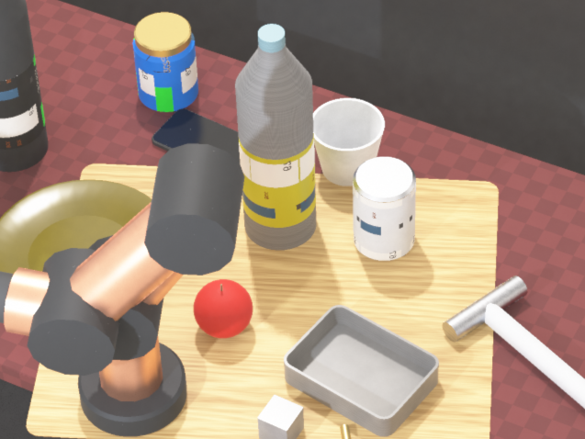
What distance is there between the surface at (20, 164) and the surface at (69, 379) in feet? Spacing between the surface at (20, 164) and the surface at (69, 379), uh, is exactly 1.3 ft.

1.3 ft

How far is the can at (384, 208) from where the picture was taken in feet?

9.4 ft

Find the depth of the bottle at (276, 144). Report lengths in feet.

9.3 ft

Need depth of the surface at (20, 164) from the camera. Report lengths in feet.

10.1 ft

